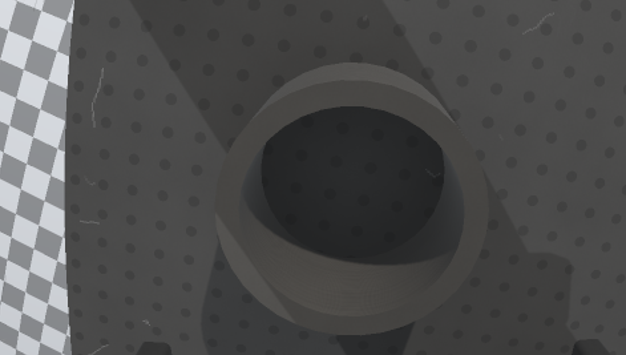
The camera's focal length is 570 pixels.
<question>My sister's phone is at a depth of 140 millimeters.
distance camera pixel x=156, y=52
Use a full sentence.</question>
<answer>In camera coordinates, pixel x=156, y=52 has a depth of 225 millimeters.</answer>
